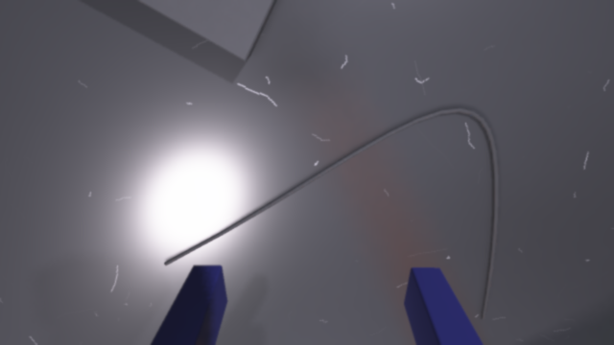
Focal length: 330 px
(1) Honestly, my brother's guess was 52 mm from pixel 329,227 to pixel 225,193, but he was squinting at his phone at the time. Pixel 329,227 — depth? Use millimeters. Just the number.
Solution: 239
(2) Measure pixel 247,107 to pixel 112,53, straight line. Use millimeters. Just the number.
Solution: 78
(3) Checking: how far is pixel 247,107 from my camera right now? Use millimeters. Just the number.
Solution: 197
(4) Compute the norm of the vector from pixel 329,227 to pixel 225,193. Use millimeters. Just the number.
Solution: 78
